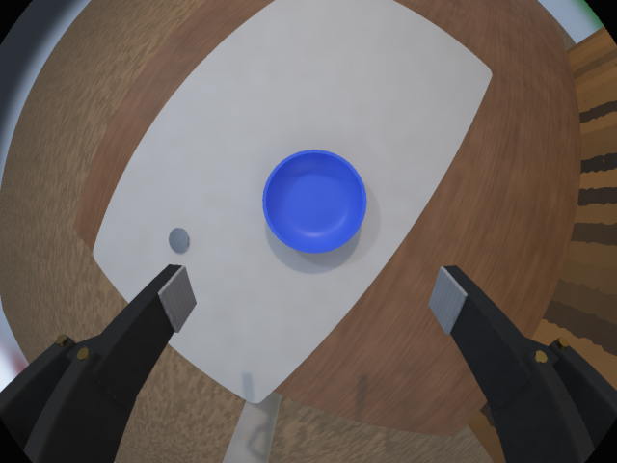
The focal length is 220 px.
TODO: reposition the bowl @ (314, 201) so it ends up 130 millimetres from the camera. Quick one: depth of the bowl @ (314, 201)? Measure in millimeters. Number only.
192
